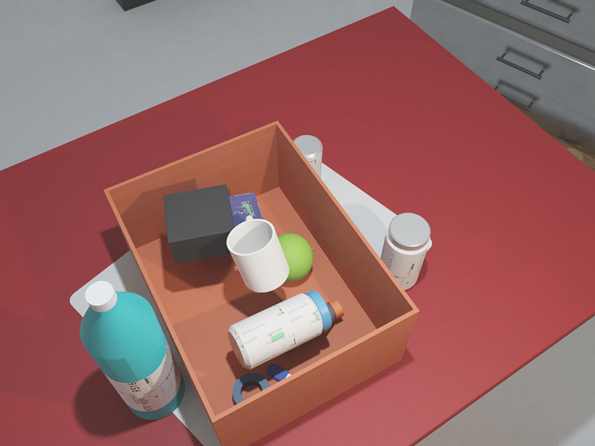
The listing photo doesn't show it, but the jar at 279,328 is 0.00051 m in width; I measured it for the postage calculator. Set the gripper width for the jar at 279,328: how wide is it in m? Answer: I think there's been a mix-up: it looks like 0.07 m, not 0.00051 m.
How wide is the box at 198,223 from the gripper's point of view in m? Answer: approx. 0.1 m
